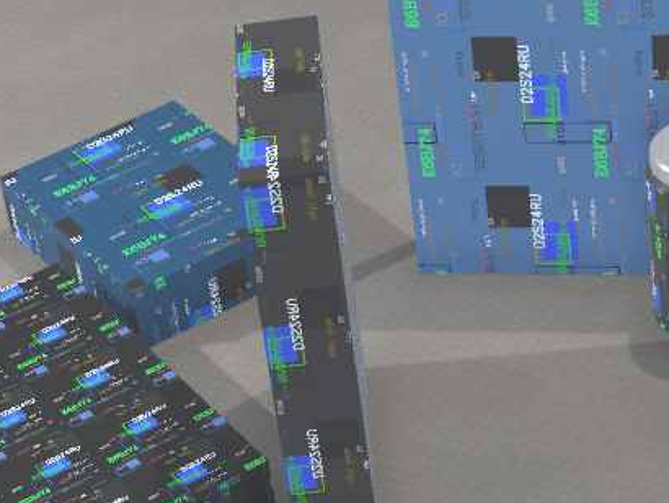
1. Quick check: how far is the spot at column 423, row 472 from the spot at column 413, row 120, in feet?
About 0.9 feet apart.
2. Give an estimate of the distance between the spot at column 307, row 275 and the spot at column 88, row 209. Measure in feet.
My estimate is 1.4 feet.
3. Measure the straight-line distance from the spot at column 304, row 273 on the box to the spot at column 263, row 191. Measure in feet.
roughly 0.2 feet
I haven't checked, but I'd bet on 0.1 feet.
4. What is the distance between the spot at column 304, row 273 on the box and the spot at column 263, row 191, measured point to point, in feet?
Somewhere around 0.2 feet.
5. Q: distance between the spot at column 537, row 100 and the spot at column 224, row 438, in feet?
It's about 1.1 feet.
